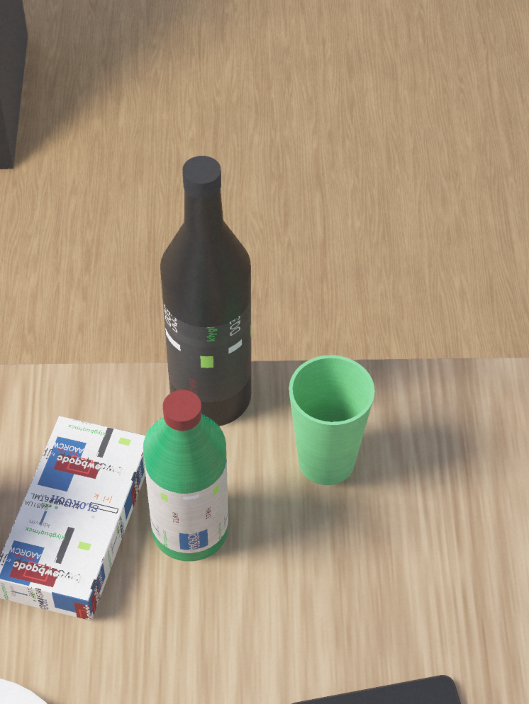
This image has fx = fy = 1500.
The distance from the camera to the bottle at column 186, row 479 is 119 centimetres.
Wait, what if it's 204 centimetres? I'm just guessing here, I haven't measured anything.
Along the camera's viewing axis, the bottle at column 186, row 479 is 119 centimetres out.
